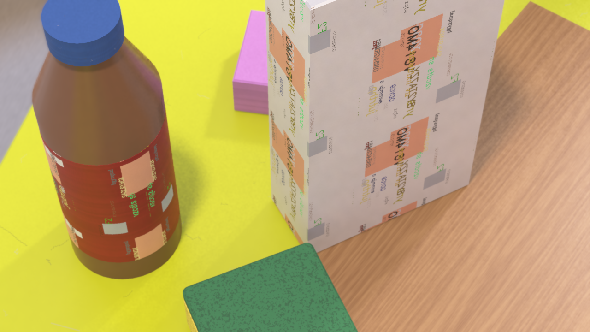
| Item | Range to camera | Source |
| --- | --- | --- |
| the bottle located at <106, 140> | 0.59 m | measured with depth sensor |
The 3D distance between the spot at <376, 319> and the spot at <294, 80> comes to 0.158 m.
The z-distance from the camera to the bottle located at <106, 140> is 0.59 m.
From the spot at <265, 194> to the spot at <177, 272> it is 0.073 m.
